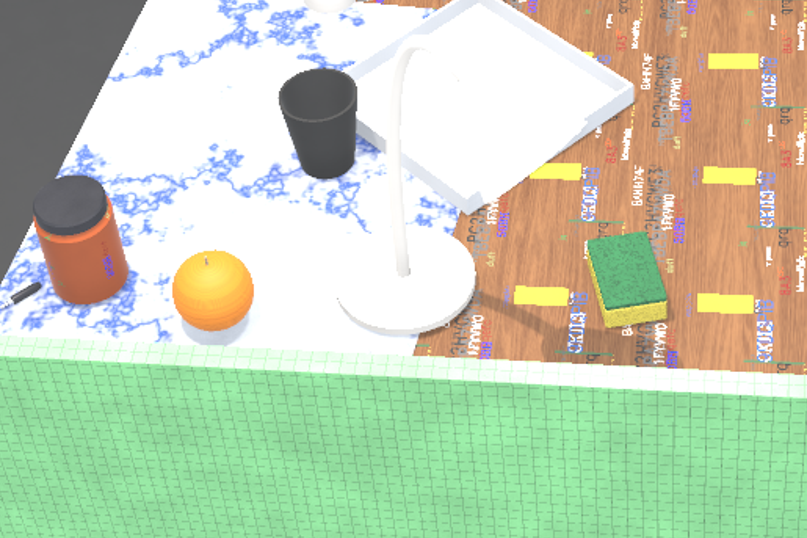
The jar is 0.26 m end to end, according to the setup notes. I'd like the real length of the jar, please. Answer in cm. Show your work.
Actual size = 26.0 cm (given)
Answer: 26.0 cm
